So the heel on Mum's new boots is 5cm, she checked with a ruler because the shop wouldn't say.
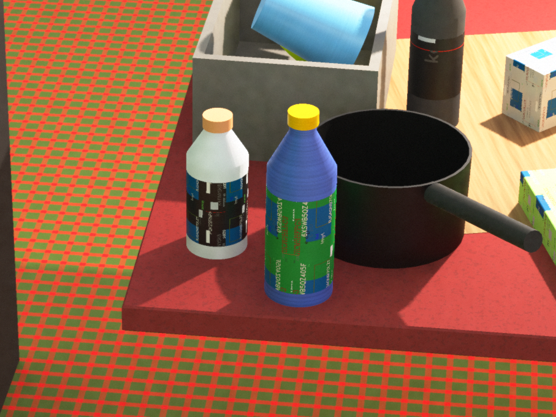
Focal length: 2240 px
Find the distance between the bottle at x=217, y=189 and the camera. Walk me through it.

Physical span ≈ 6.2 cm
Edges: (186, 183), (247, 183)
Span in the image = 247 − 186 = 61 px
Depth = focal length × physical span / span in the image = 2240 × 6.2 / 61 = 227.7 cm
